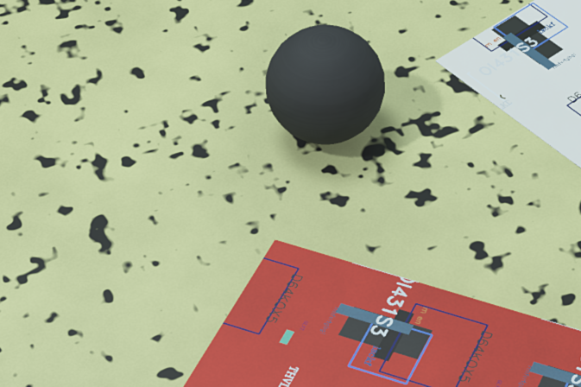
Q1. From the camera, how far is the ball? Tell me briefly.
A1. The distance between the lens and the ball is 30.4 inches.

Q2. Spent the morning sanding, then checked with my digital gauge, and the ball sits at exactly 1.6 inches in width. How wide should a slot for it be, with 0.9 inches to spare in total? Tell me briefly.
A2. It works out to 2.5 inches.

